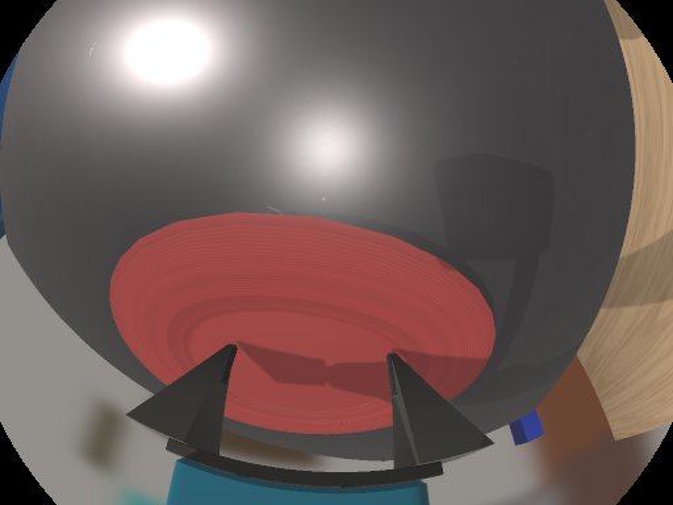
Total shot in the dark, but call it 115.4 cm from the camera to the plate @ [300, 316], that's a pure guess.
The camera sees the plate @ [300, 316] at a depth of 9.7 cm.
